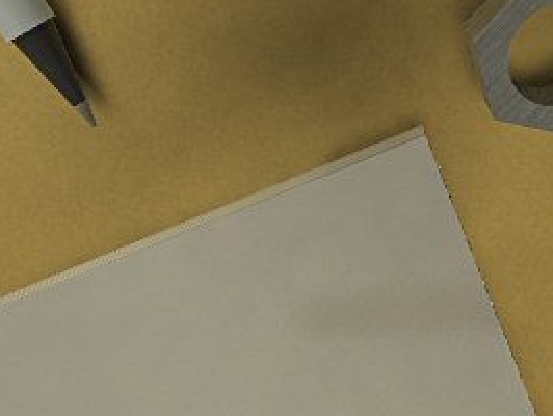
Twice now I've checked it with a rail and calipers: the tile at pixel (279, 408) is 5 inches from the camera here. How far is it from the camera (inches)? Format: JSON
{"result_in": 5}
